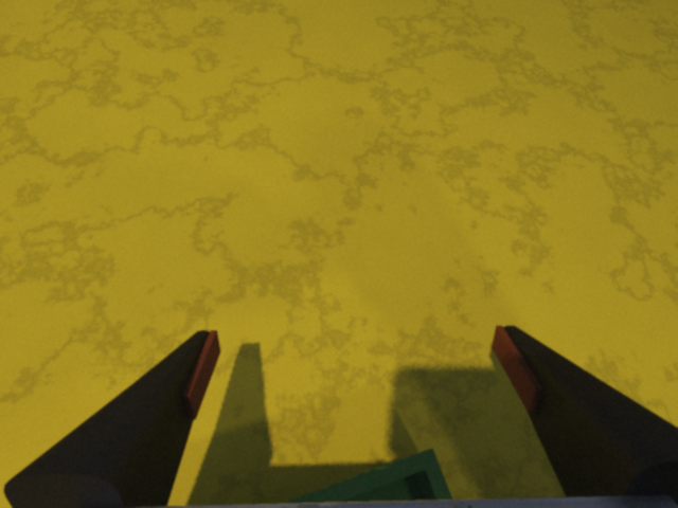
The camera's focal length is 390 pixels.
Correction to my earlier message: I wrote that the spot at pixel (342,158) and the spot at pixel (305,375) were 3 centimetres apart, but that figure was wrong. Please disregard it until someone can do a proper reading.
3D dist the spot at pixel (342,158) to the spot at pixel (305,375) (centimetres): 13.8
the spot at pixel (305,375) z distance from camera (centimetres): 18.1
